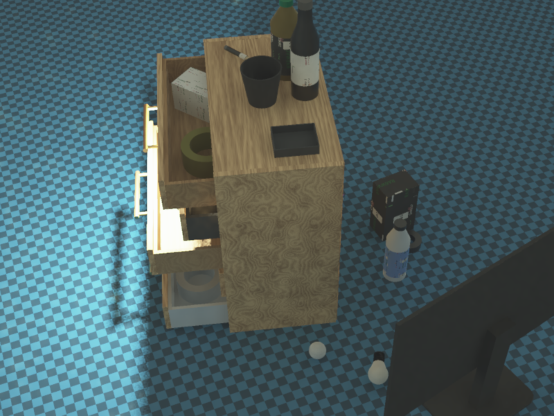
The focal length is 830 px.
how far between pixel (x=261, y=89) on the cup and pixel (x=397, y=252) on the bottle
approx. 0.56 metres
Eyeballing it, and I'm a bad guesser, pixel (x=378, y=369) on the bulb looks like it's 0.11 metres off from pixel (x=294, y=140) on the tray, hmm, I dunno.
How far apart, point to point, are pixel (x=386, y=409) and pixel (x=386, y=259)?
approx. 0.53 metres
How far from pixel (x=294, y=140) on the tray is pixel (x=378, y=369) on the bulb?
approx. 0.56 metres
